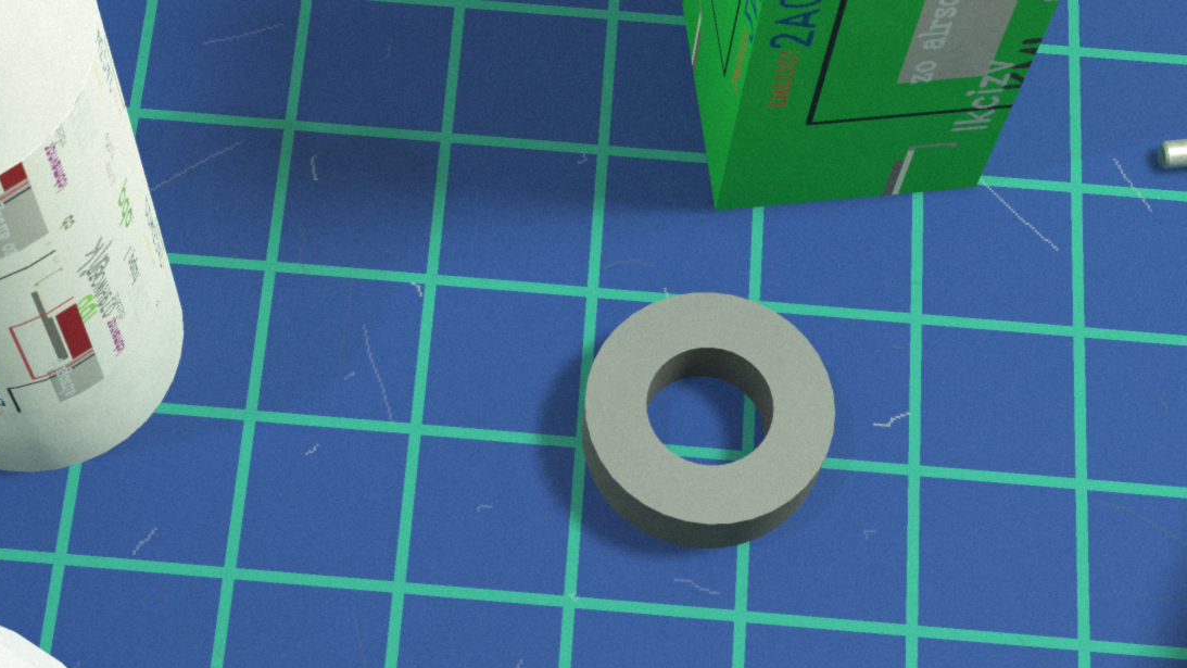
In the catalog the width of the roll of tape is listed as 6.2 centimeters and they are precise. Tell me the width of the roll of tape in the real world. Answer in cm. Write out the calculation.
Real size ≈ 6.2 cm (as stated)
There's nothing to calculate: the width is 6.2 cm.
